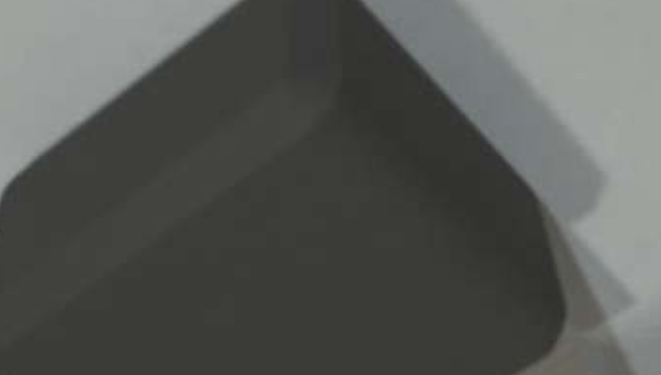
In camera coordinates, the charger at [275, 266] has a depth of 0.079 m.
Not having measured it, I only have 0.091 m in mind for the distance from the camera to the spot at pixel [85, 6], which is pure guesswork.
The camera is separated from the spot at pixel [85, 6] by 0.092 m.
